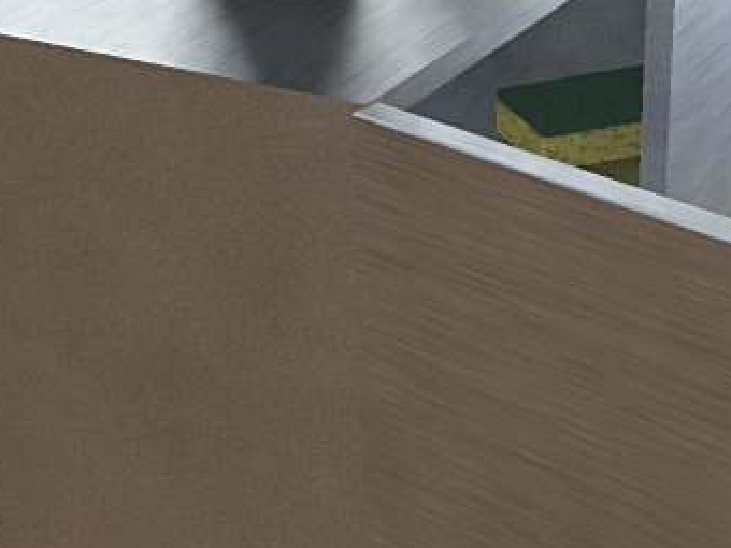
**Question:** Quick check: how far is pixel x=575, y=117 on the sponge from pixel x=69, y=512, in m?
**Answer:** 0.381 m

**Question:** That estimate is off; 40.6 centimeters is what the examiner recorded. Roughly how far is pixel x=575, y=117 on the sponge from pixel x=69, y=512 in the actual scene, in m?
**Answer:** 0.406 m

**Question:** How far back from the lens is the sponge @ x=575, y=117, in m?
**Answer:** 1.246 m

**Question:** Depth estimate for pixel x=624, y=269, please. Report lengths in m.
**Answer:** 0.754 m

